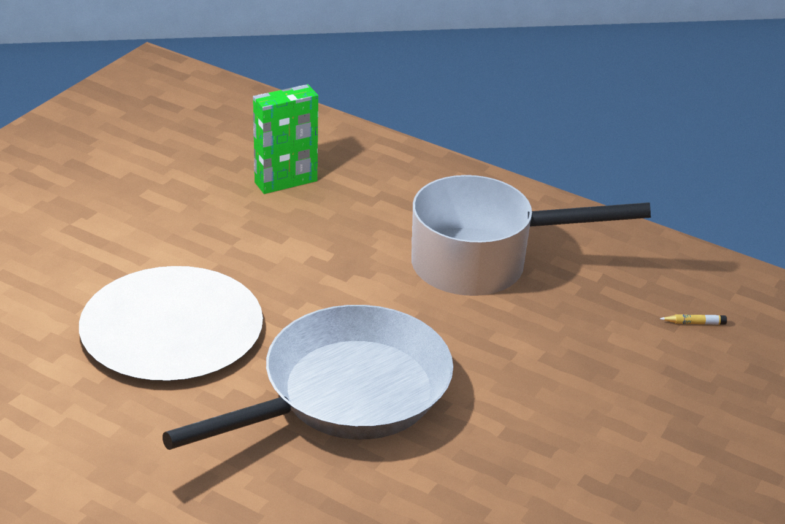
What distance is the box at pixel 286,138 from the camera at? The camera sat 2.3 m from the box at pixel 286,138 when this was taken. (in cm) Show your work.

Depth = 230.0 cm (given)
Answer: 230.0 cm
